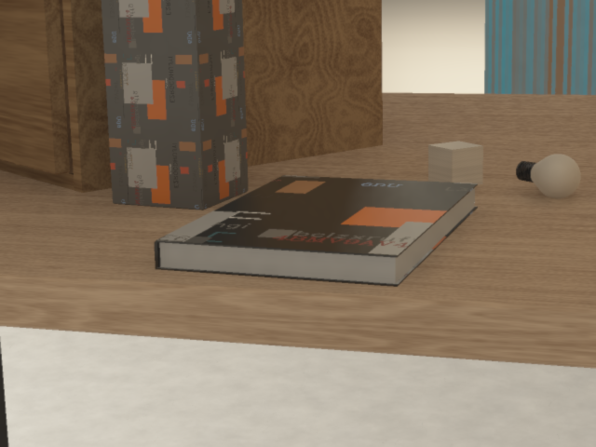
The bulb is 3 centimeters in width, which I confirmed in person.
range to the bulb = 72 centimeters.
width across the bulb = 3 centimeters.
